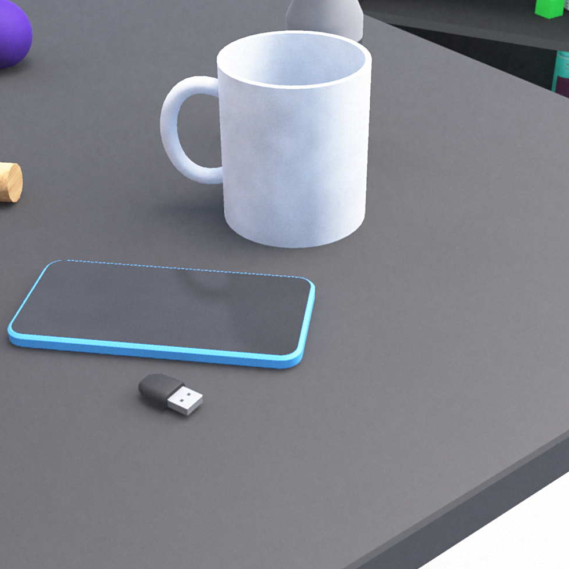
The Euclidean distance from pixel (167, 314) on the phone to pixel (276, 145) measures 114 millimeters.
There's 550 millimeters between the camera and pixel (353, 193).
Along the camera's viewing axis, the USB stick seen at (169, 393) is 436 millimeters out.
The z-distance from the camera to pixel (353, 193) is 550 millimeters.
